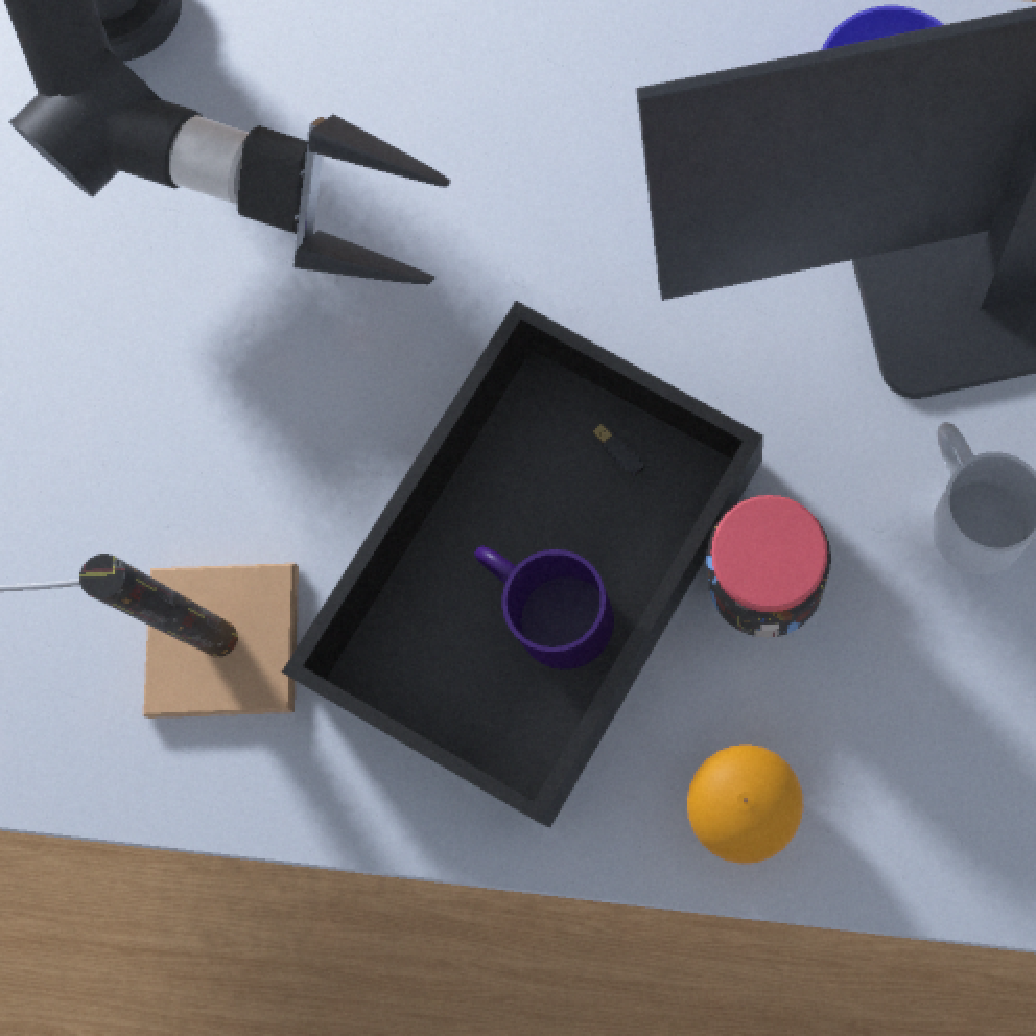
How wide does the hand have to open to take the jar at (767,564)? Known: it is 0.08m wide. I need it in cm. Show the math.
Physical size ≈ 8.0 cm (from the question)
There's nothing to calculate: the width is 8.0 cm.
